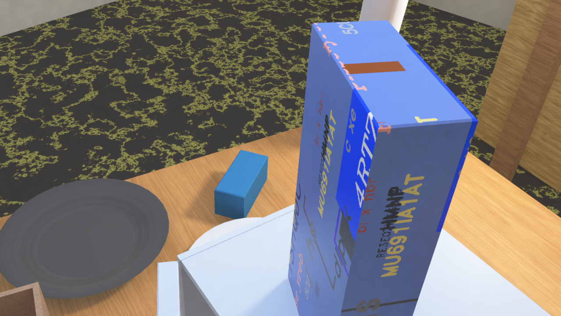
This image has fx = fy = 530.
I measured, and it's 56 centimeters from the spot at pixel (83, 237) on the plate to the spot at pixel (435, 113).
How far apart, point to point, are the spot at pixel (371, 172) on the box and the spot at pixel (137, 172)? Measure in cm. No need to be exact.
168
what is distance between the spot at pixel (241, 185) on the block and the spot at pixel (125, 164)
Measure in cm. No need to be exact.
123
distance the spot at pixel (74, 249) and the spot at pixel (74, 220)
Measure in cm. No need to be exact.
5
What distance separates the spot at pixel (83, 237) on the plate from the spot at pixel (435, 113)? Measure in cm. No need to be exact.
56
